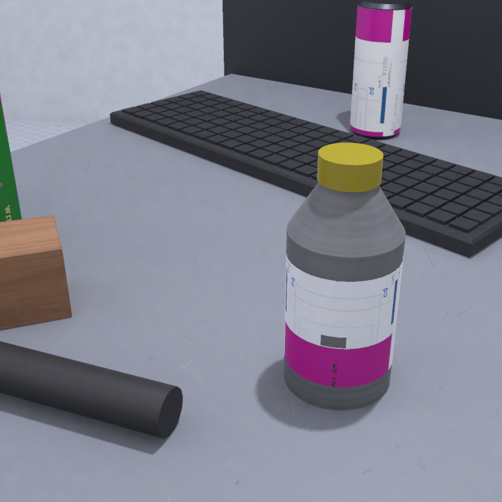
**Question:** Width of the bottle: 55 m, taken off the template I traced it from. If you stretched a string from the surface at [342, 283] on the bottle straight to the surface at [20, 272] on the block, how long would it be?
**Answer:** ~196 mm.

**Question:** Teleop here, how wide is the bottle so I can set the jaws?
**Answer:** Roughly 55 mm. The 55 m figure must have the wrong number or unit.

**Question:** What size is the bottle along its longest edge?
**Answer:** ~134 mm.

